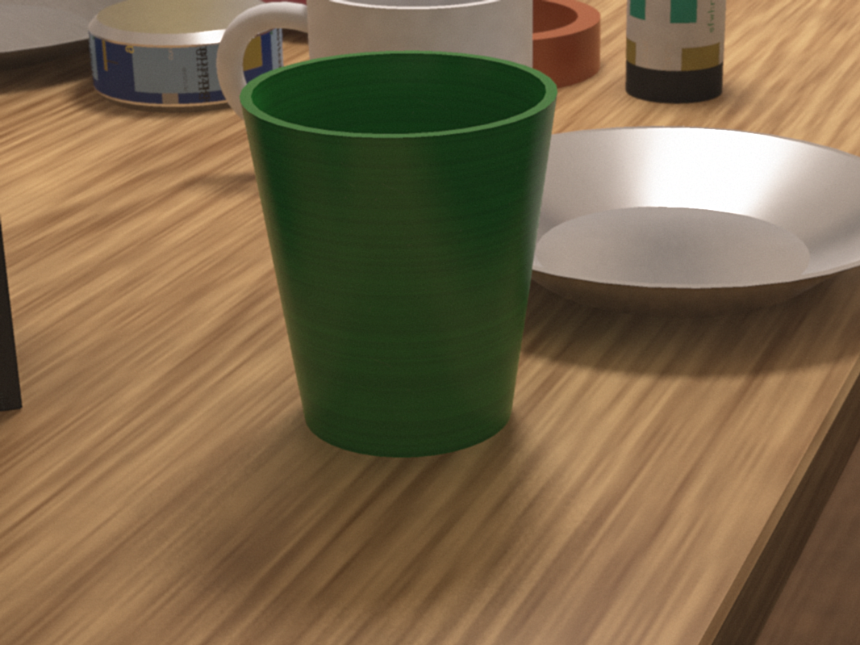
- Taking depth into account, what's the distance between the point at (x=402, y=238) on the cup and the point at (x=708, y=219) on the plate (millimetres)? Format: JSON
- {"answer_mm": 223}
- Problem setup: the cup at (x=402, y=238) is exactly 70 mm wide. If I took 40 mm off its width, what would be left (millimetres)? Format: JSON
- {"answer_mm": 30}
